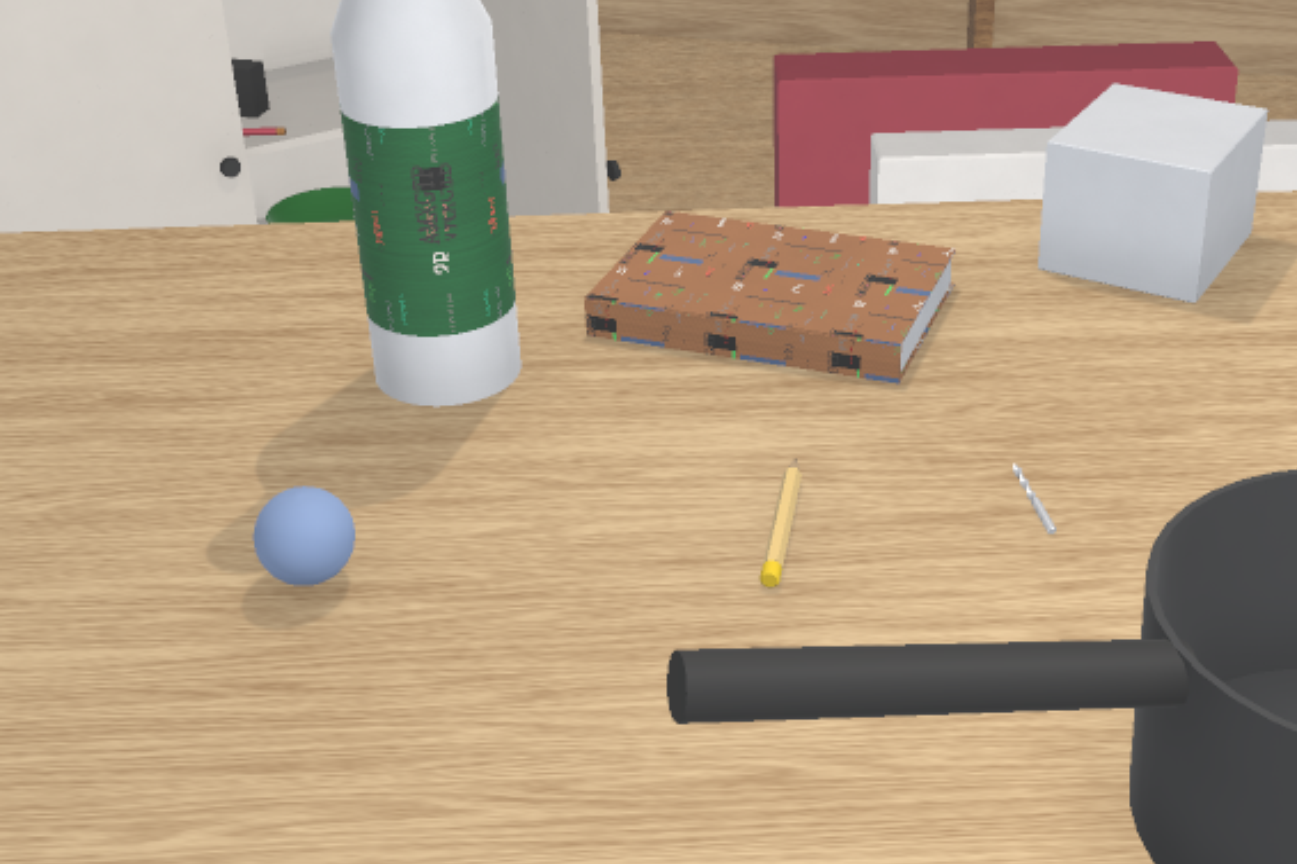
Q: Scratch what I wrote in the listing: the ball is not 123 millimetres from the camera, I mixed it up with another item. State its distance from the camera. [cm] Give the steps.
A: True size: about 4.1 cm
Endpoints: (255, 536), (354, 536)
Size in the image = 354 - 255 = 99 px
Focal length: about 1820 px
Distance from the camera = focal length * true size / size in the image = 1820 * 4.1 / 99 = 75.4 cm
